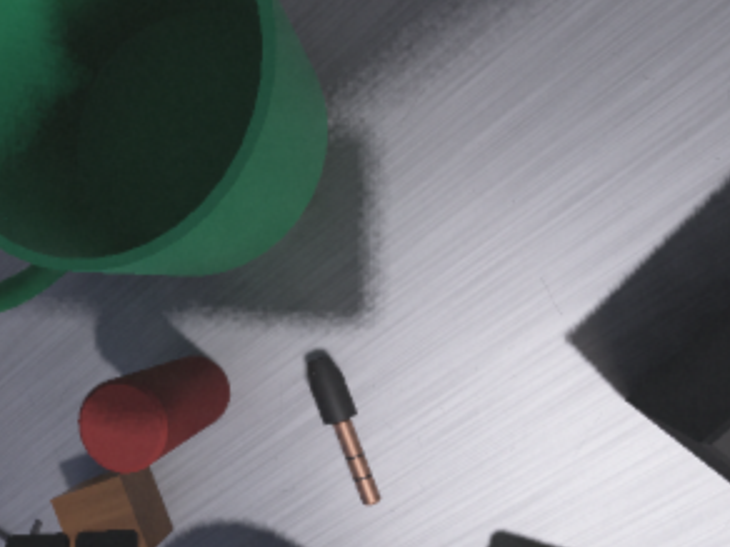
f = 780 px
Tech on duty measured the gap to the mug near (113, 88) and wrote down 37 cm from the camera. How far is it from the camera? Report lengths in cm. 37 cm.
